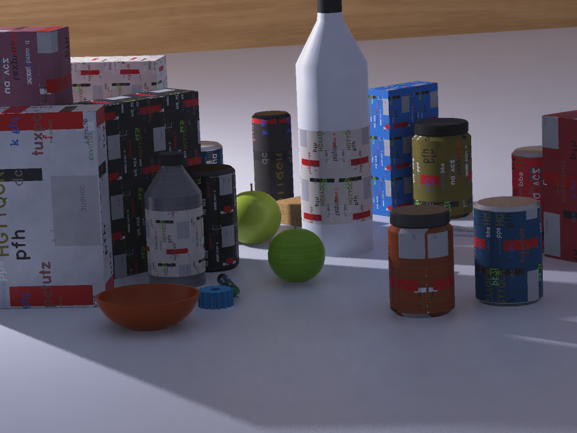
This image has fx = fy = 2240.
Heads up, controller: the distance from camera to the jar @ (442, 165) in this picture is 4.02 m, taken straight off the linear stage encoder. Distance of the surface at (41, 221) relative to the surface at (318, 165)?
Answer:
I get 0.54 m.
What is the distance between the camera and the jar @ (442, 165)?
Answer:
It's 4.02 m, as stated.
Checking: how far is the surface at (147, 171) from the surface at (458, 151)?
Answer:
It comes to 0.64 m.
